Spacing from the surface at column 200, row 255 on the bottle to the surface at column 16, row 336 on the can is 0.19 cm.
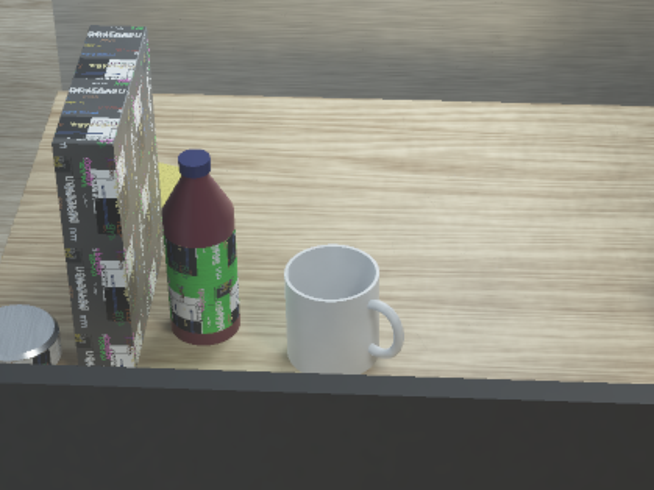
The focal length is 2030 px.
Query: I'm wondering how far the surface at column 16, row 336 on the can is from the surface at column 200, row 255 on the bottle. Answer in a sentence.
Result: I think there's been a mix-up: it looks like 0.19 m, not 0.19 cm.
